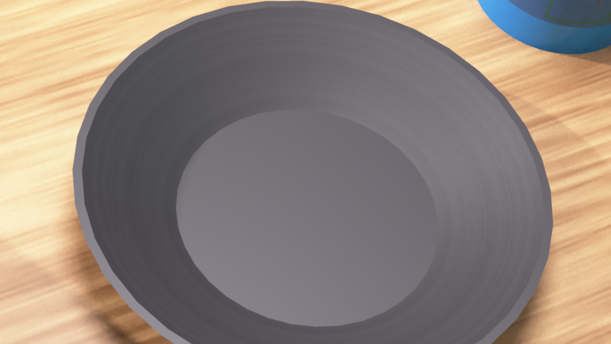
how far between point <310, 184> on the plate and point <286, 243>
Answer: The distance is about 3 cm.
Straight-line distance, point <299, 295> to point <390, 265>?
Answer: Roughly 3 cm.
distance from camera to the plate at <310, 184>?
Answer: Somewhere near 57 cm.
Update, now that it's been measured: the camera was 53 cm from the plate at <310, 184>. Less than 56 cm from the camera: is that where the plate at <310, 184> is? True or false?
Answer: True
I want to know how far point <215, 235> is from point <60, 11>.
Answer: 10 cm
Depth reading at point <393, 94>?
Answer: Depth: 55 cm.
